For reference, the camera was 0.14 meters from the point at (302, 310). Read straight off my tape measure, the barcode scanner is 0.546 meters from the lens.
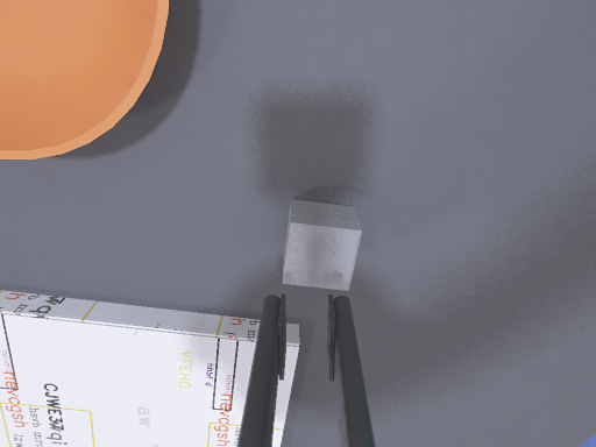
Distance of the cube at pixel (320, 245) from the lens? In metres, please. 0.107 meters
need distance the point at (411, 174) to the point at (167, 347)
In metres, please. 0.1 meters
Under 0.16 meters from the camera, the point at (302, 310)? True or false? true
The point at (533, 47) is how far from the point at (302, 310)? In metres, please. 0.107 meters
